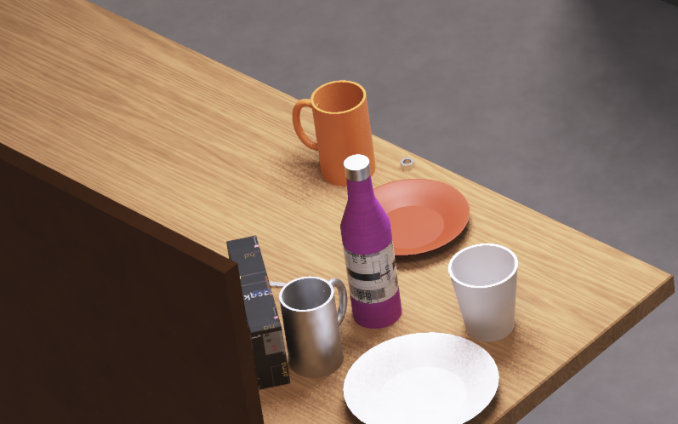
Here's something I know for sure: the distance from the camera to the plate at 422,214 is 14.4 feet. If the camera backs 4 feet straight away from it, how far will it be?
18.4 feet
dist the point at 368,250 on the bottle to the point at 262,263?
0.4 feet
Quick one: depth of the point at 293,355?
13.8 feet
